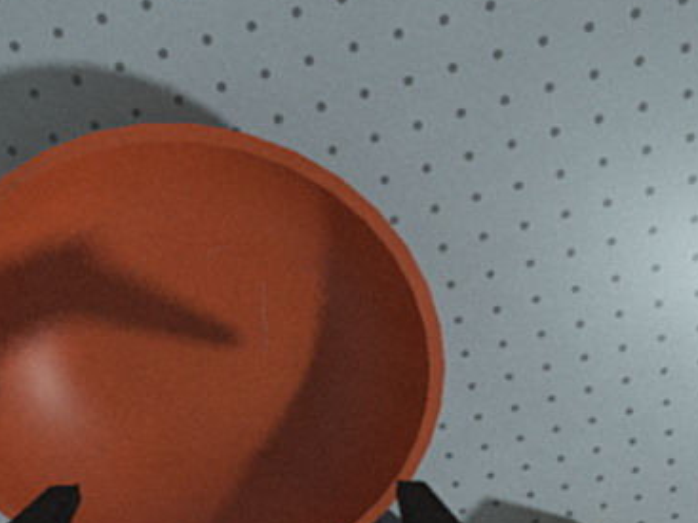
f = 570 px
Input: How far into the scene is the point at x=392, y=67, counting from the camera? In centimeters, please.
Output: approx. 12.2 centimeters
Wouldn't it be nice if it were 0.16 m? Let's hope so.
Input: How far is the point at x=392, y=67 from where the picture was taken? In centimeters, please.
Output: approx. 12.2 centimeters
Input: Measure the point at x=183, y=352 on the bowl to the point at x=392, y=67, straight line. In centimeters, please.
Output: approx. 8 centimeters
